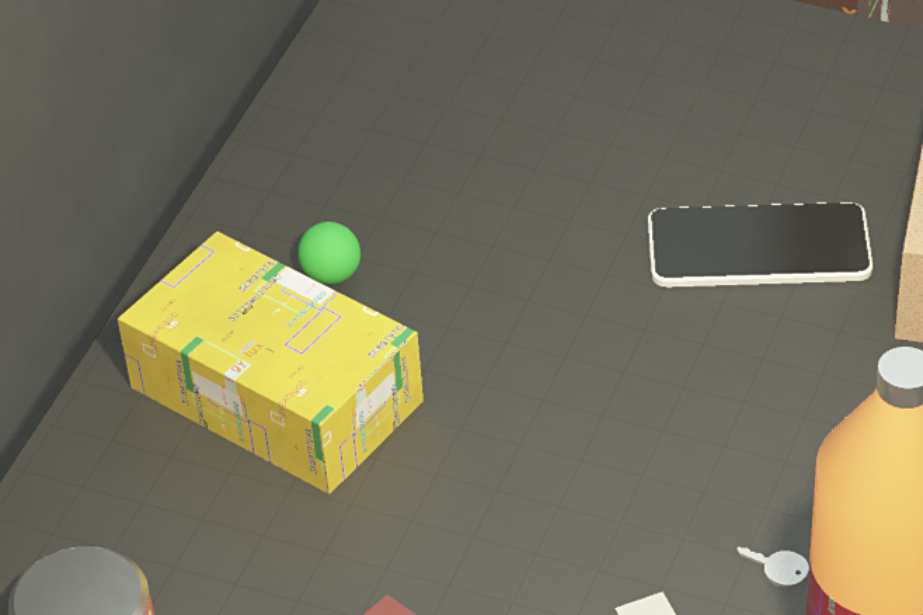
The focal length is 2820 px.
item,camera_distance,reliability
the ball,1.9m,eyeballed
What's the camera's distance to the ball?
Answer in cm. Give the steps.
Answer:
Physical span ≈ 4.1 cm
Edge pixels: (307, 231), (349, 274)
Span in the image = √((349 - 307)² + (274 - 231)²) = 60 px
Distance from the camera = focal length · physical span / span in the image = 2820 · 4.1 / 60 = 192.7 cm
